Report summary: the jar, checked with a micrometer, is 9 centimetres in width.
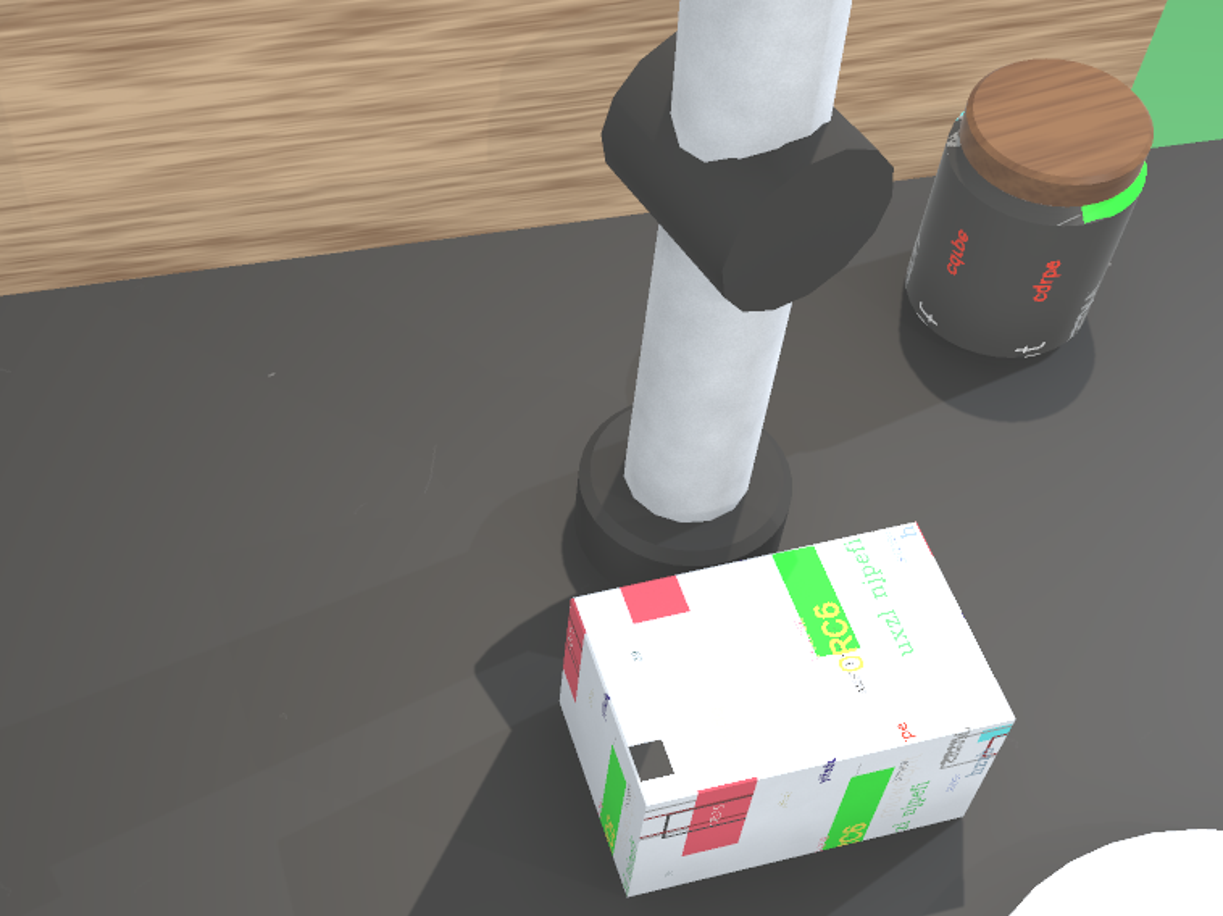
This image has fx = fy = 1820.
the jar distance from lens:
85 centimetres
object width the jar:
9 centimetres
